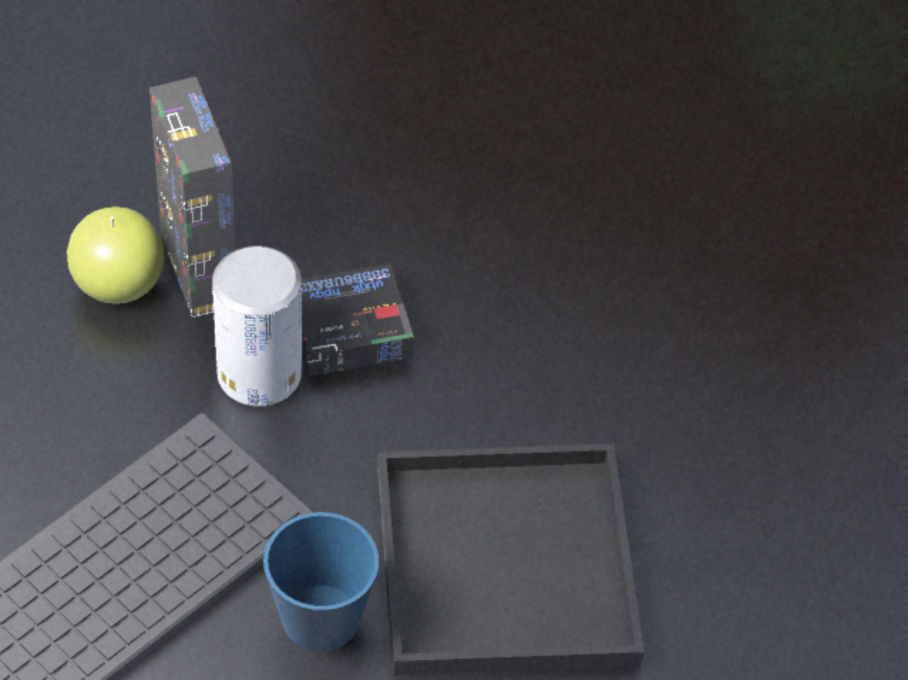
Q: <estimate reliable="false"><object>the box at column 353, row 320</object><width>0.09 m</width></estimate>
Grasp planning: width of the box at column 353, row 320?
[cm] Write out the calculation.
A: Distance from the camera ≈ 184.8 cm
Edge pixels: (301, 328), (404, 309)
Size in pixels = sqrt((404 - 301)^2 + (328 - 309)^2) = 105 px
Focal length ≈ 2360 px
Physical size = distance from the camera * size in pixels / focal length = 184.8 * 105 / 2360 = 8.2 cm
